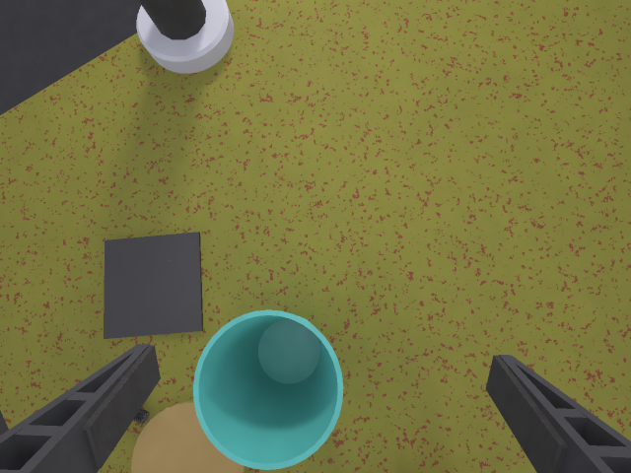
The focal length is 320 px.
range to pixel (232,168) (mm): 299
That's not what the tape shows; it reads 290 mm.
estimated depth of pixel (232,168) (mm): 290
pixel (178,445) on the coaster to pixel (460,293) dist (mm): 260
